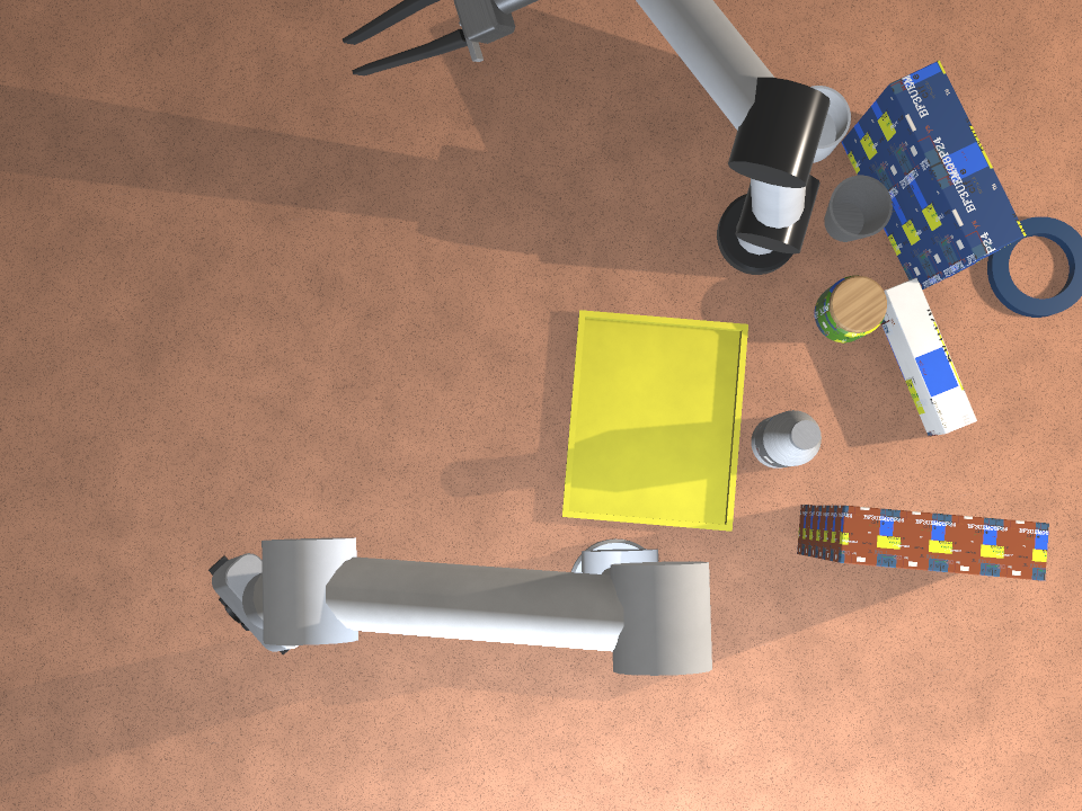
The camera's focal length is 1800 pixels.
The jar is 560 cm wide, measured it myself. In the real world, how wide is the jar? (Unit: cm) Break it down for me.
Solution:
560 cm can't be right, so I'll go by the picture.
Distance from the camera ≈ 197.7 cm
Edges: (836, 283), (865, 335)
Span in the image = √((865 − 836)² + (335 − 283)²) = 60 px
Actual span = distance from the camera × span in the image ÷ focal length = 197.7 × 60 ÷ 1800 = 6.6 cm
